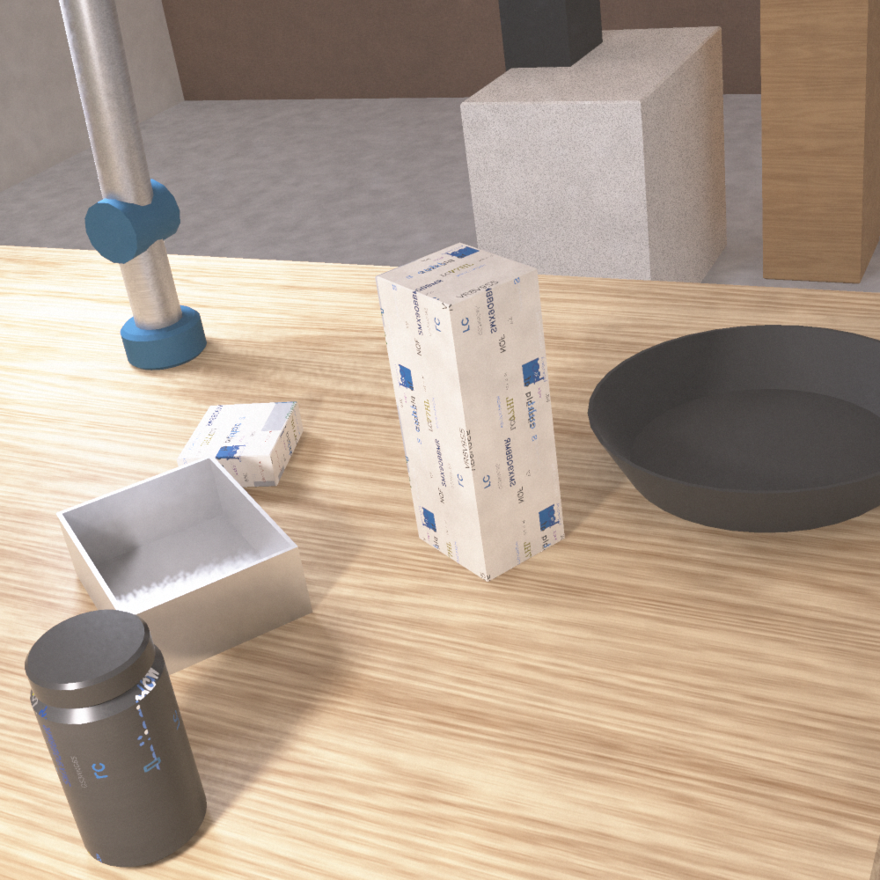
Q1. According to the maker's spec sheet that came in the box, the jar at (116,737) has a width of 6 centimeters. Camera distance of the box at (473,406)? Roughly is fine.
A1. 72 centimeters

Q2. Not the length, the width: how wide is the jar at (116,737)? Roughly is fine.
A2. 6 centimeters

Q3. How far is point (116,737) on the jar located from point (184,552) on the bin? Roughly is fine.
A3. 29 centimeters

